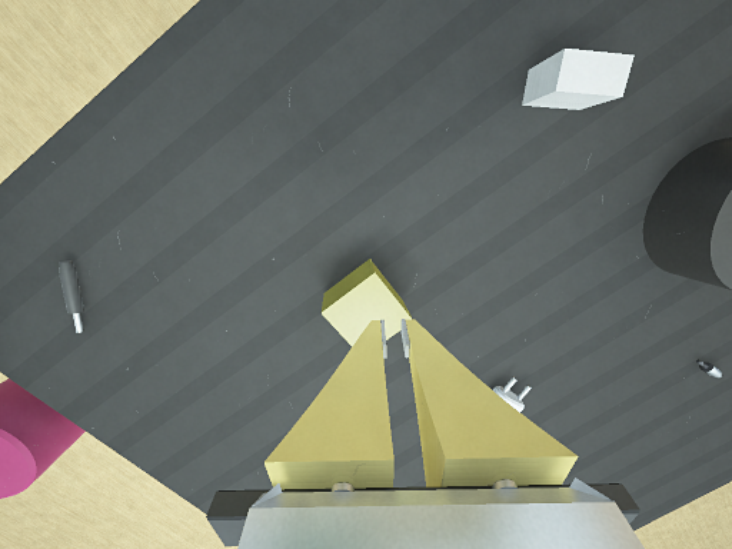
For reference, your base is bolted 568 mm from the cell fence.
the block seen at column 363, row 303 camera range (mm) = 206
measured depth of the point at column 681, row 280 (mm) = 266
